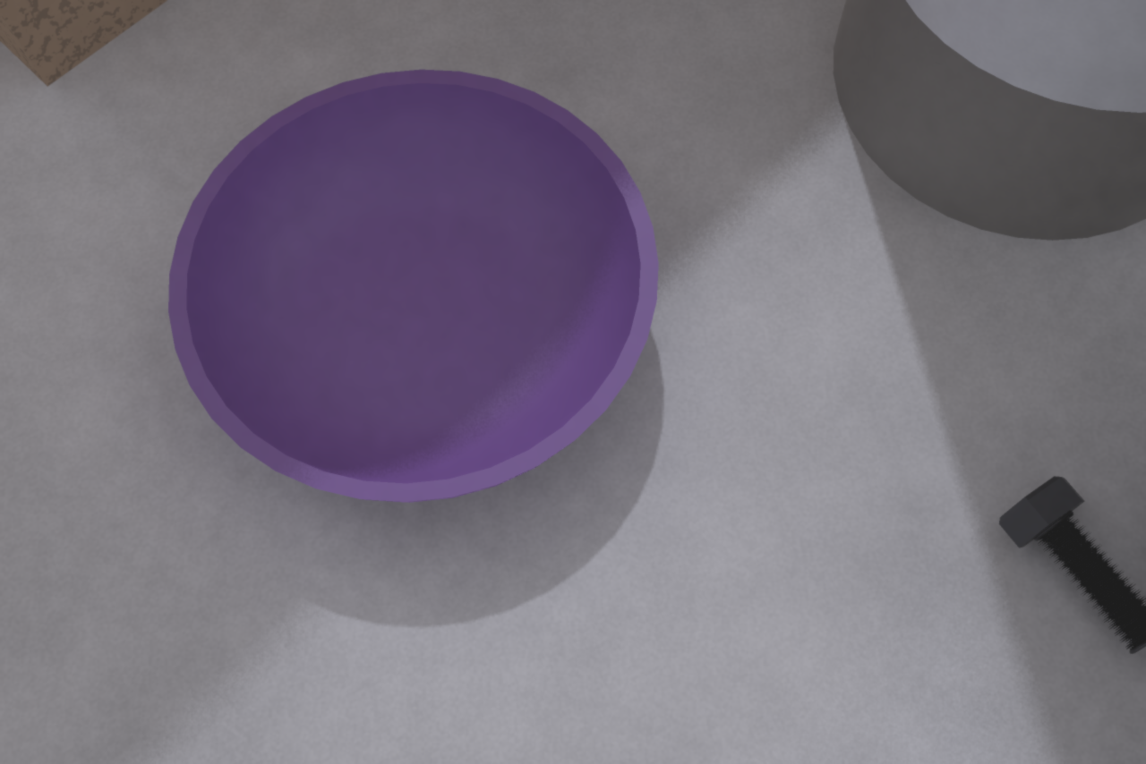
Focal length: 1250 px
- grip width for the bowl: 8.2 centimetres
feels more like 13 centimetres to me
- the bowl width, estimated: 8.2 centimetres
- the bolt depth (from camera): 20 centimetres
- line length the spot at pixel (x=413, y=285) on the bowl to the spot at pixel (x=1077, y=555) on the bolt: 12.1 centimetres
